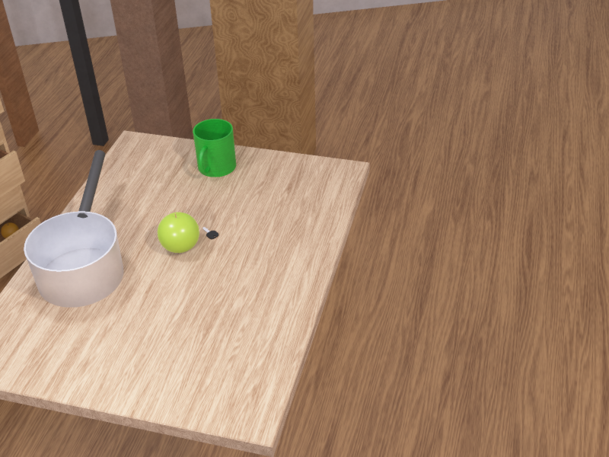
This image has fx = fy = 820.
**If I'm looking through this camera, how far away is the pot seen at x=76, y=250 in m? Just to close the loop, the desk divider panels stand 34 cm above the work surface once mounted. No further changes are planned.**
Maybe 1.65 meters.

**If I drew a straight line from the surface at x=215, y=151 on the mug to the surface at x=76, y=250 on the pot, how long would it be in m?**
Around 0.36 meters, point to point.

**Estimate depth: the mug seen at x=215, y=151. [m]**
The camera is 1.79 meters from the mug seen at x=215, y=151.

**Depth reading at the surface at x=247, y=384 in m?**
About 1.39 meters from the camera.

